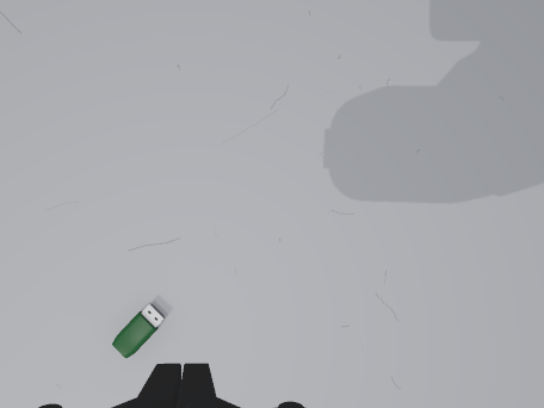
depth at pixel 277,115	38 centimeters
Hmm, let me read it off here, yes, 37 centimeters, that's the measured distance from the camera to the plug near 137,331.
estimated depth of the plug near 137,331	37 centimeters
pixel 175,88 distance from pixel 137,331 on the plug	16 centimeters
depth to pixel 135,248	38 centimeters
